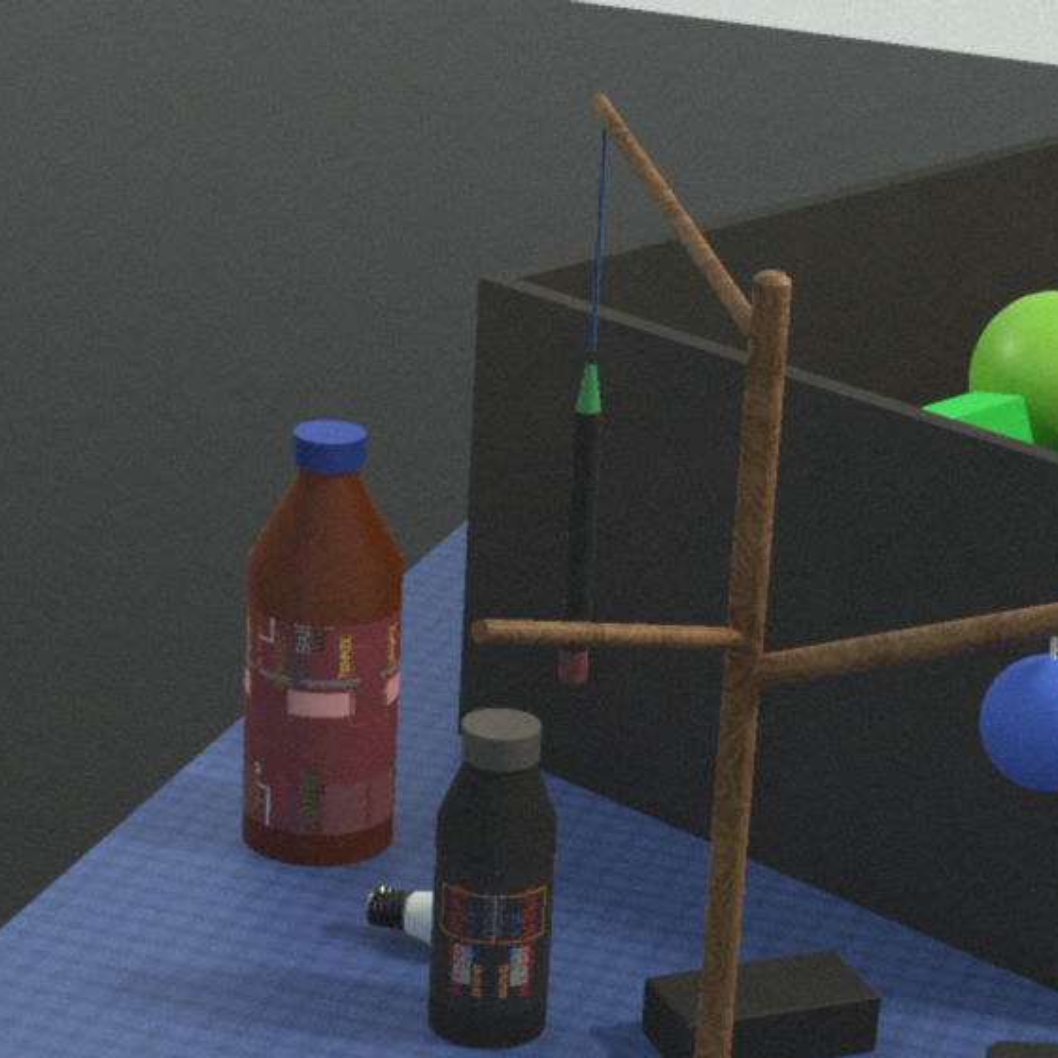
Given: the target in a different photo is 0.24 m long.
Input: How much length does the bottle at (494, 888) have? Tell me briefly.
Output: The longest visible dimension of the bottle at (494, 888) is 0.133 m.
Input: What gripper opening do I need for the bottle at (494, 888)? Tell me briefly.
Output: The bottle at (494, 888) has a width of 0.045 m.
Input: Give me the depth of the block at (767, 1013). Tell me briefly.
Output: The range from the camera to the block at (767, 1013) is 1.36 m.
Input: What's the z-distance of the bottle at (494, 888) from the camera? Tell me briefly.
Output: The bottle at (494, 888) is at a depth of 1.345 m.
